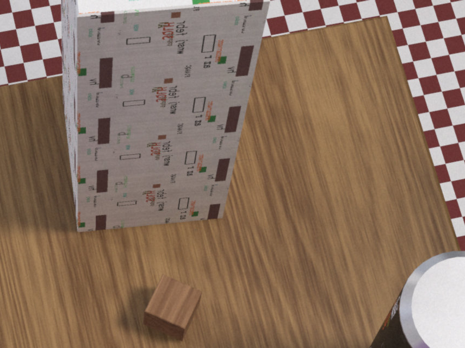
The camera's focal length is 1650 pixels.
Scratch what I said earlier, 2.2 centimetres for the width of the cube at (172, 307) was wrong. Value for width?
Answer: 2.1 centimetres.
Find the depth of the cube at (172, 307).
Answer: 76.2 centimetres.
